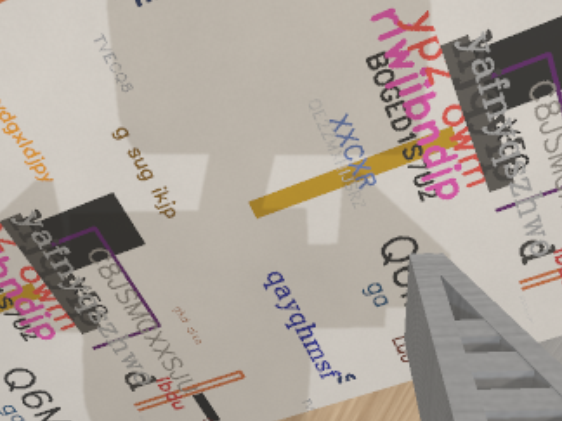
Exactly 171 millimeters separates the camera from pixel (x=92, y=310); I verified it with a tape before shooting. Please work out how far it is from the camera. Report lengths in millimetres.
No need to estimate: it's 171 millimeters.
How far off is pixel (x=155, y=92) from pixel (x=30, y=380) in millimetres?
Straight line: 83 millimeters.
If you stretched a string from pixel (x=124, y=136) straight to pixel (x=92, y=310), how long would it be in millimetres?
Straight line: 45 millimeters.
